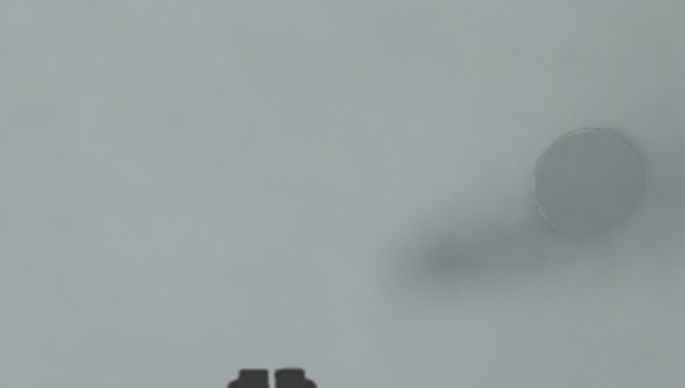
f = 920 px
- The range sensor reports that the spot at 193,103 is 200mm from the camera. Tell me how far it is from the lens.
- 200mm.
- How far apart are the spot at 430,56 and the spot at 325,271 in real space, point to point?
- Around 55mm.
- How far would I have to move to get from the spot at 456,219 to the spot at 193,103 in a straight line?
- Around 65mm.
